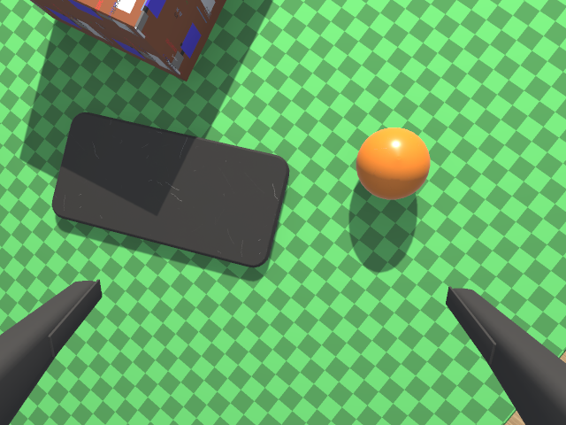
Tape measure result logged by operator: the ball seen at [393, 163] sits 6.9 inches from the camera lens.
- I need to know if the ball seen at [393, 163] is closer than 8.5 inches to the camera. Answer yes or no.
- Yes.
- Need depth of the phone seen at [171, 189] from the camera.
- Approx. 8.4 inches.
